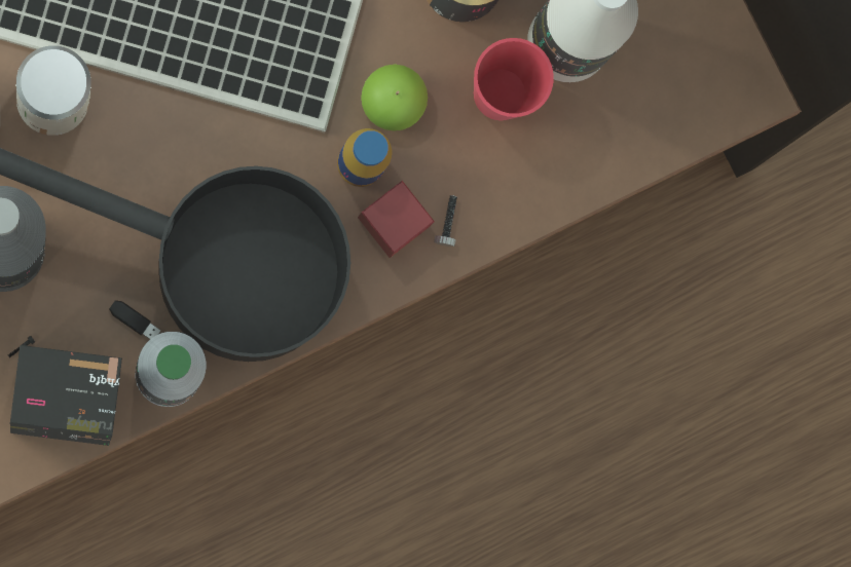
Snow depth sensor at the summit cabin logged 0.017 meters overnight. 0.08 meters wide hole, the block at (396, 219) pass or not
Yes
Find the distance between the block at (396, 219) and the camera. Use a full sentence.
The distance from the camera to the block at (396, 219) is 3.98 meters.
